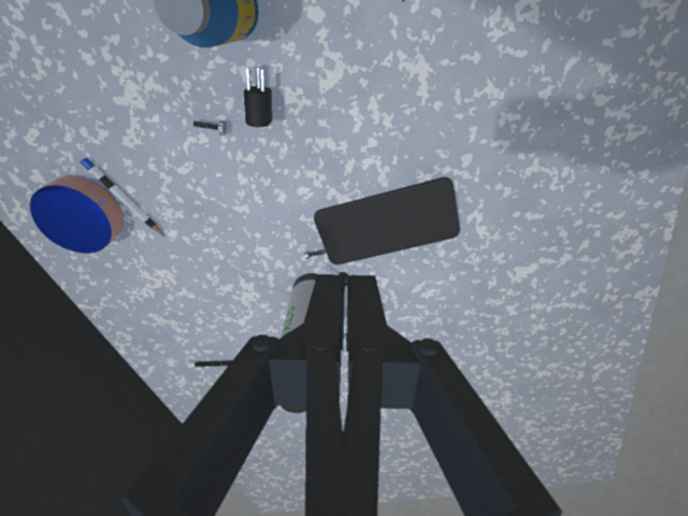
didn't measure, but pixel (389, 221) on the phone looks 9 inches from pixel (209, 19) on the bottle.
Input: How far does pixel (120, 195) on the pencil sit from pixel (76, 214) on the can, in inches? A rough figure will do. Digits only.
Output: 2
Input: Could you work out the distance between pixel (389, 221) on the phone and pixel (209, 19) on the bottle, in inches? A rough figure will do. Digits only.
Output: 10
